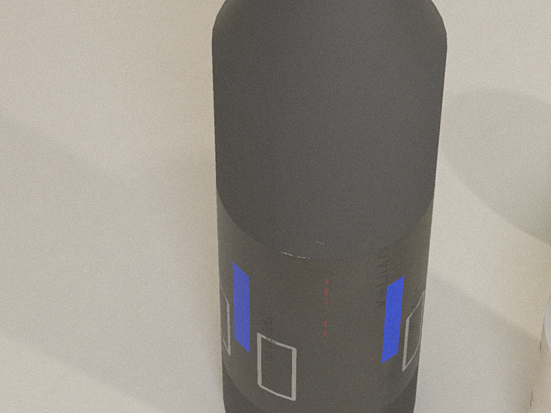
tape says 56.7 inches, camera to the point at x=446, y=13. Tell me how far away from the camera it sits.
56.7 inches
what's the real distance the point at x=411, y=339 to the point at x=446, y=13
Approx. 14.1 inches
